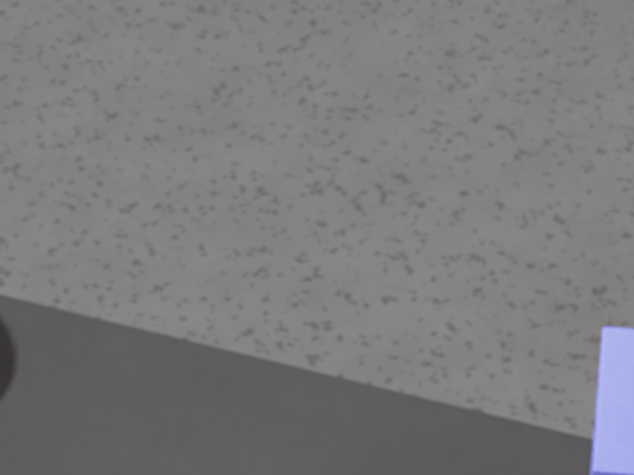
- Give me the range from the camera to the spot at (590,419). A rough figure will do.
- Depth: 190 centimeters.
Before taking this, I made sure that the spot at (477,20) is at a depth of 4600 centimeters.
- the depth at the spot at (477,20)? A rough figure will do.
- It looks closer to 228 centimeters, so I'd double-check that 4600 centimeters.
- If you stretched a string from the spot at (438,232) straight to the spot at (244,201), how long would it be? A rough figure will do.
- They're about 14 centimeters apart.
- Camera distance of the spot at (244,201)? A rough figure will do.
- The camera is 209 centimeters from the spot at (244,201).
